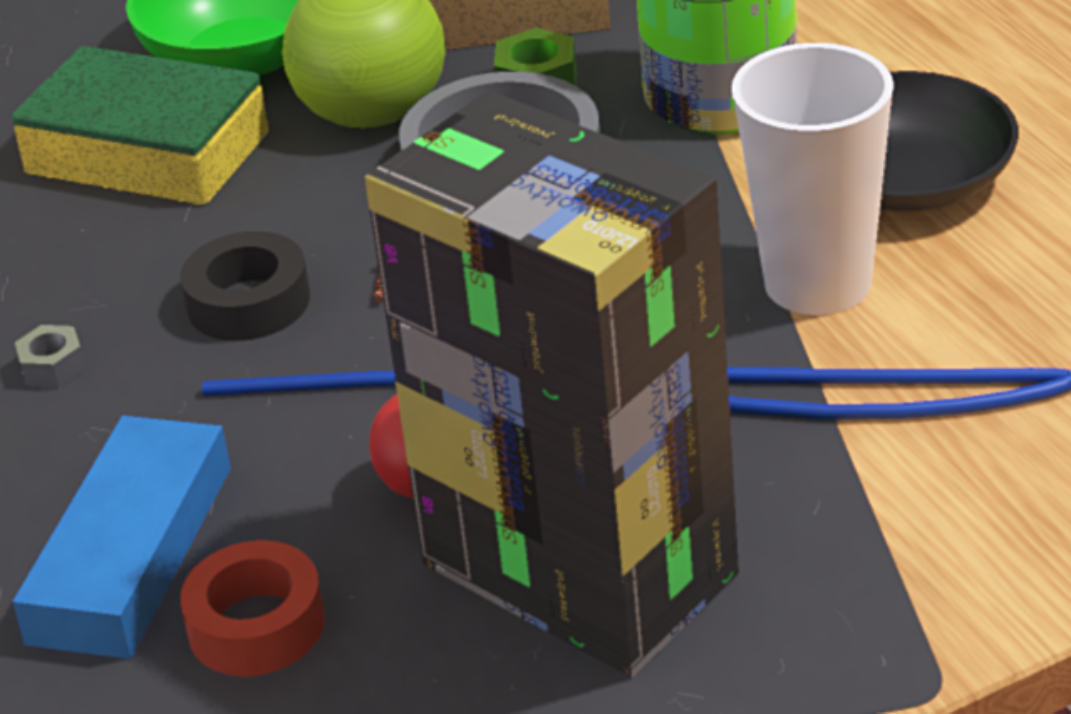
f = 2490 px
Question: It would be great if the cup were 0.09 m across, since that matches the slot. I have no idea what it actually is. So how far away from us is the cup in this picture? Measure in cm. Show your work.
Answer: Actual span ≈ 5.4 cm
Edge pixels: (748, 179), (880, 179)
Span in pixels = 880 - 748 = 132 px
Depth = focal length · actual span / span in pixels = 2490 · 5.4 / 132 = 101.9 cm
